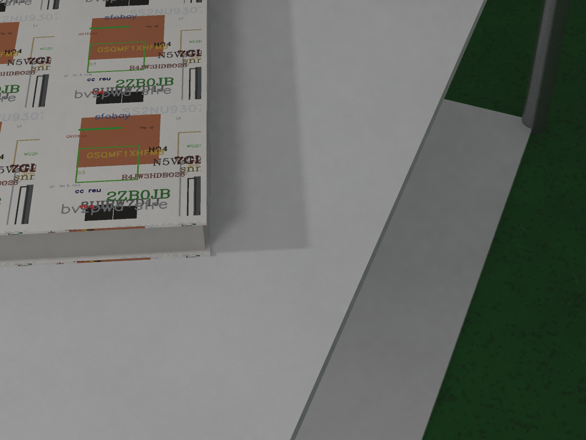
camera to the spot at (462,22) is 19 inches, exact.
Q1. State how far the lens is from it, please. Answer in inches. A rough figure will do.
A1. 19 inches.

